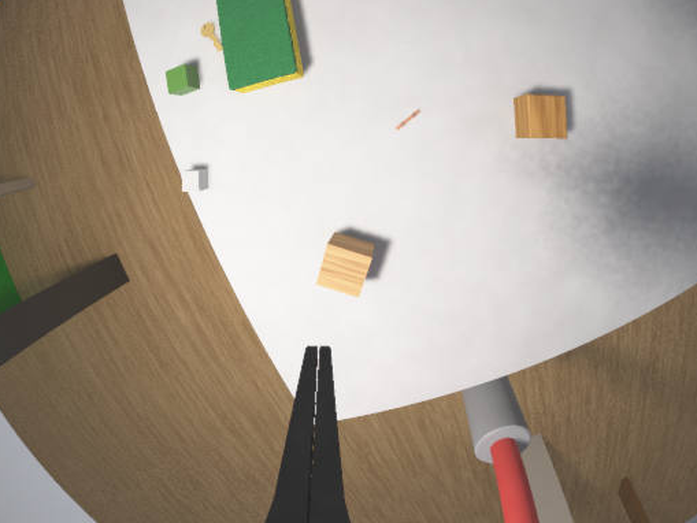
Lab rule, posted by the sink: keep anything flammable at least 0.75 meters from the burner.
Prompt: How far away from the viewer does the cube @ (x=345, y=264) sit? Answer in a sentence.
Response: The distance between the lens and the cube @ (x=345, y=264) is 0.349 meters.

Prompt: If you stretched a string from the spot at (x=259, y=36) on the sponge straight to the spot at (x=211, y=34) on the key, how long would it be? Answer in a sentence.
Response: Taking depth into account, the spot at (x=259, y=36) on the sponge and the spot at (x=211, y=34) on the key are 0.082 meters apart.

